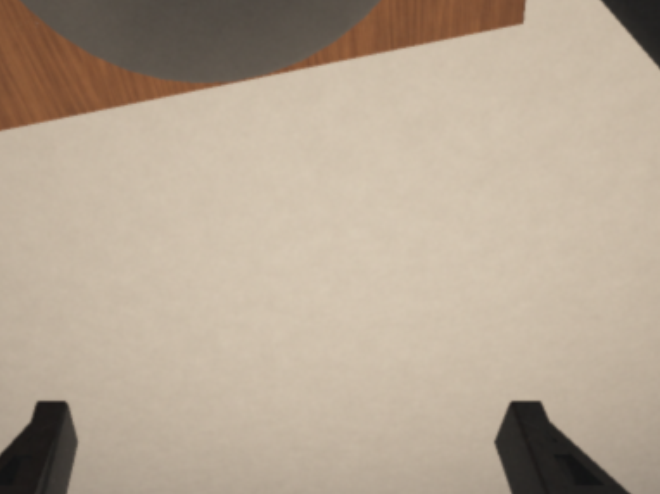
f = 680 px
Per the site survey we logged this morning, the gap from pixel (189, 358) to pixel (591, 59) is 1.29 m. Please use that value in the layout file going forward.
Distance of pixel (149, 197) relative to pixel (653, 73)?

It comes to 1.1 m.

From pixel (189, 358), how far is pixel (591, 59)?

It comes to 1.29 m.

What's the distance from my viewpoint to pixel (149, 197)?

That's 1.56 m.

